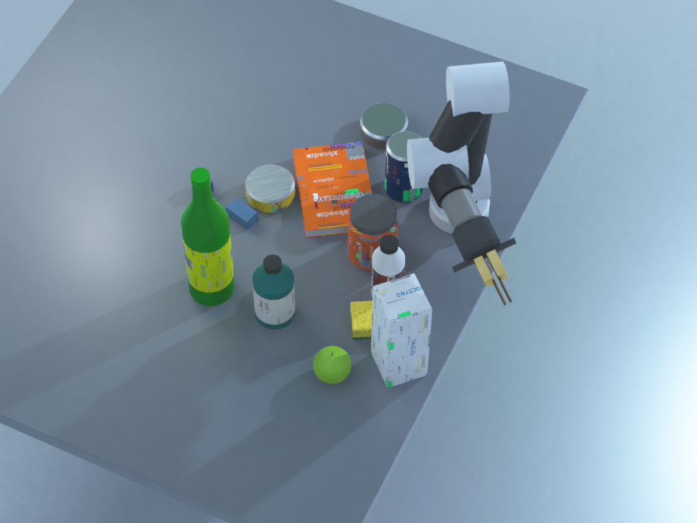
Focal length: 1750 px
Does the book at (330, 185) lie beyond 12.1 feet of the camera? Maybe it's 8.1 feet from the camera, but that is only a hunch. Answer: No
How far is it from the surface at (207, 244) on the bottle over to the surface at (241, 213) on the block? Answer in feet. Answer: 0.8
